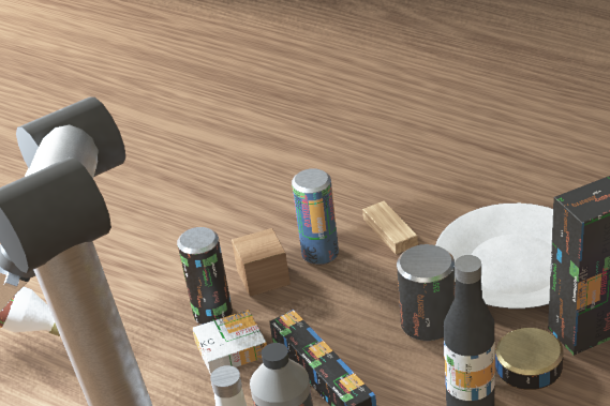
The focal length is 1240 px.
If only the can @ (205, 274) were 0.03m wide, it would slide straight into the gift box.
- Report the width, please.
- 0.05m
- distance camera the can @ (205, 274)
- 1.6m
